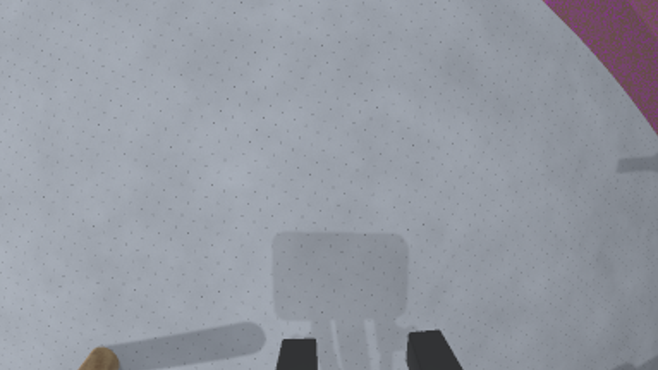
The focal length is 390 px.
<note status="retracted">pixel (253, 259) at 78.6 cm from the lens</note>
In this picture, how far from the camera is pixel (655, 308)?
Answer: 33.4 cm.
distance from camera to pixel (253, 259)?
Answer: 24 cm.
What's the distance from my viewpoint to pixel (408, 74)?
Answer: 25.3 cm.
